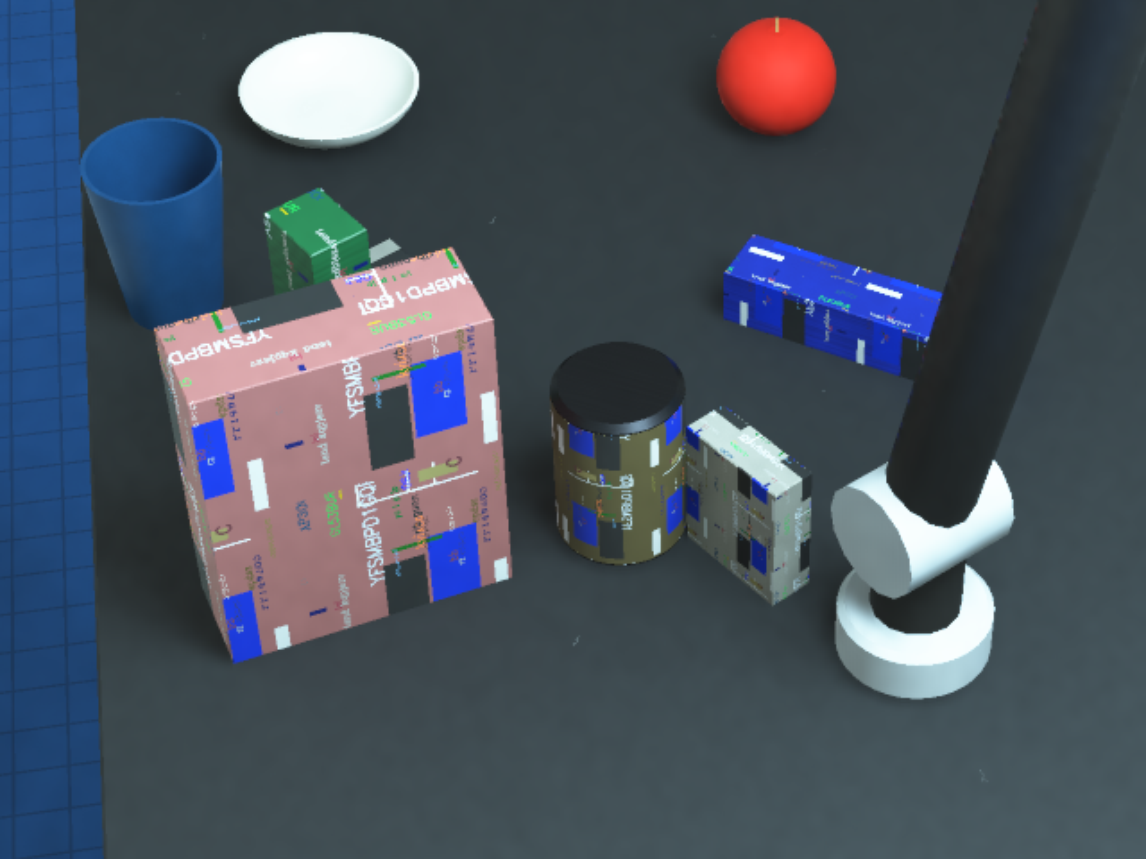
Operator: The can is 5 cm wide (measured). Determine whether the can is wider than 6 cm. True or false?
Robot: false
